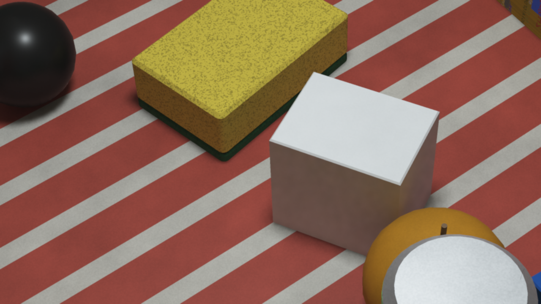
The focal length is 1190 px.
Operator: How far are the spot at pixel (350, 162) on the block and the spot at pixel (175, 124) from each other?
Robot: Roughly 132 mm.
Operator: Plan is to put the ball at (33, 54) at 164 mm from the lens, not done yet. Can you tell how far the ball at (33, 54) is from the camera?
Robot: It's 615 mm away.
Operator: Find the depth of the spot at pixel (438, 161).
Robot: Roughly 620 mm.
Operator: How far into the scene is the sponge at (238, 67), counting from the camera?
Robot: Looks like 619 mm.
